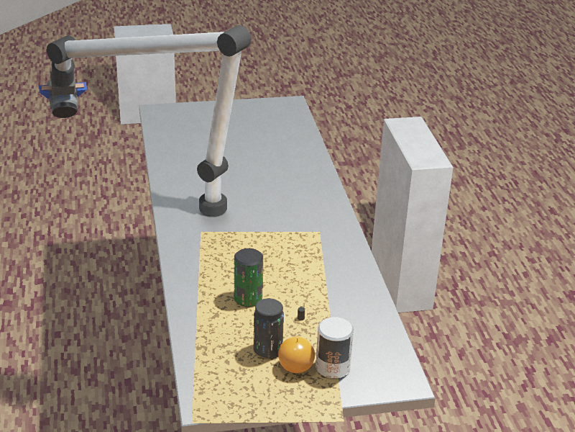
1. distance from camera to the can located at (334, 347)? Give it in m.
It's 2.02 metres away.
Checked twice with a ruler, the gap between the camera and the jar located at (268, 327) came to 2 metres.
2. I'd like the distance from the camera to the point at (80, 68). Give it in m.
The depth is 4.99 metres.
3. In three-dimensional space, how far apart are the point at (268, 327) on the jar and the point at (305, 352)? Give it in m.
Straight line: 0.09 metres.
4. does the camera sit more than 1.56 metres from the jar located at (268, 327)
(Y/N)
Y
